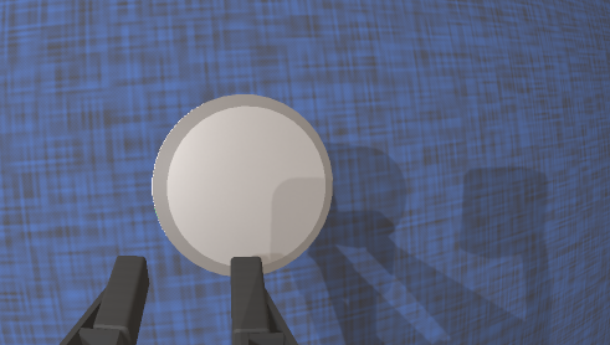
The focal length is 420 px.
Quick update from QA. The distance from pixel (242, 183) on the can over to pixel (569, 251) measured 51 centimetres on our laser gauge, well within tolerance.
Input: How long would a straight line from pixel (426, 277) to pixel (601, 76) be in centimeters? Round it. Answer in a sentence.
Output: Measured point to point, pixel (426, 277) and pixel (601, 76) are 41 centimetres apart.
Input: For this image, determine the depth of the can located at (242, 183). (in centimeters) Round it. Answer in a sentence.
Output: The camera is separated from the can located at (242, 183) by 16 centimetres.
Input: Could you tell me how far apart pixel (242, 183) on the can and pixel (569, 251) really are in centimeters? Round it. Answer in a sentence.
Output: From pixel (242, 183) on the can to pixel (569, 251) it is 51 centimetres.
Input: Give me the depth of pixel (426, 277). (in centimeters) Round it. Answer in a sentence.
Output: Along the camera's viewing axis, pixel (426, 277) is 40 centimetres out.
